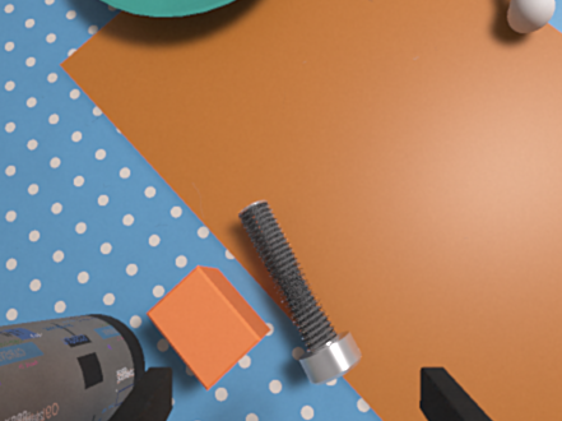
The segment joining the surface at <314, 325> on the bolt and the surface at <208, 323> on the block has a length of 55 mm.
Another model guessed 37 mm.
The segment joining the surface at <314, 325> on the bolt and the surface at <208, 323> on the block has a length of 55 mm.
